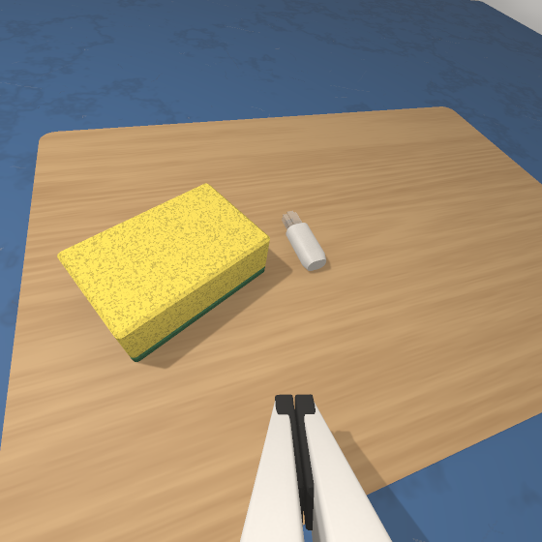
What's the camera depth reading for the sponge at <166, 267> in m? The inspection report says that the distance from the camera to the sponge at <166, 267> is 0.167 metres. 0.167 metres
